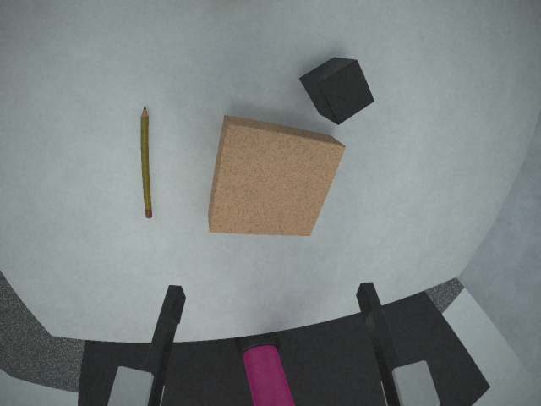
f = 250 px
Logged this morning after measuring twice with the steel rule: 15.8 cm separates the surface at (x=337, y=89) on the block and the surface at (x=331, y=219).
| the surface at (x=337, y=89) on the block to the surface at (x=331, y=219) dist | 15.8 cm |
